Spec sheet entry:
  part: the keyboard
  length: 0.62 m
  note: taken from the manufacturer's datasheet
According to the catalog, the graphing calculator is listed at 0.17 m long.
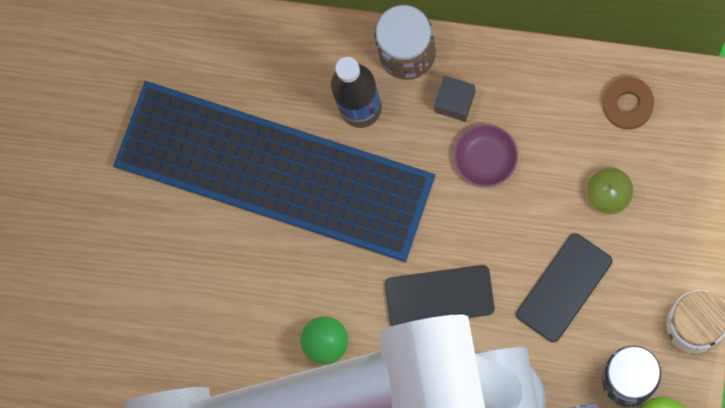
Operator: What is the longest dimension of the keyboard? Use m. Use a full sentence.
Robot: The longest visible dimension of the keyboard is 0.62 m.
